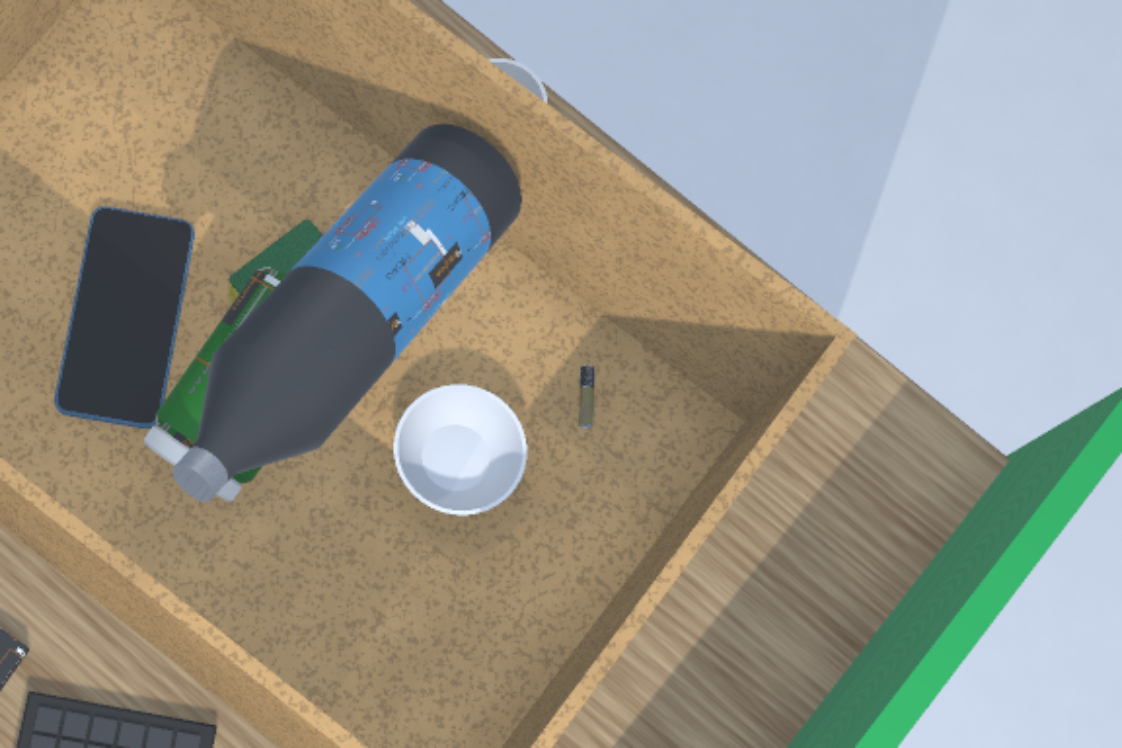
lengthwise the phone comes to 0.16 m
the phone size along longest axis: 0.16 m
